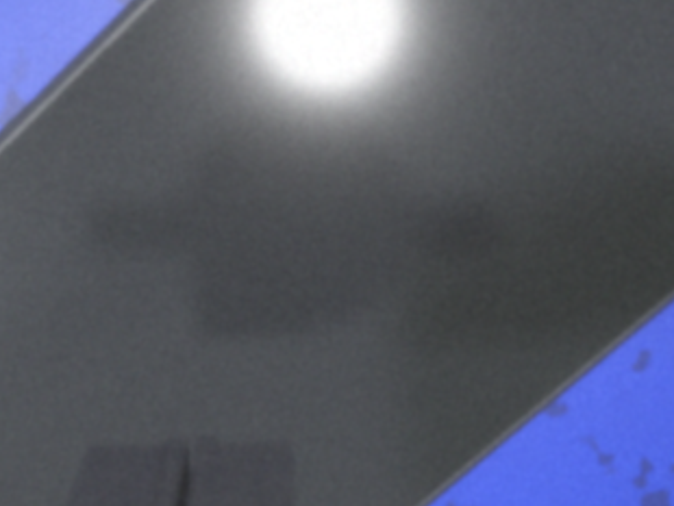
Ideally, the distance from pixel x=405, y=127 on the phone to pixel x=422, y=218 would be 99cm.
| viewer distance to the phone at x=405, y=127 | 11cm |
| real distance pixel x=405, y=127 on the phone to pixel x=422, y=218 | 1cm |
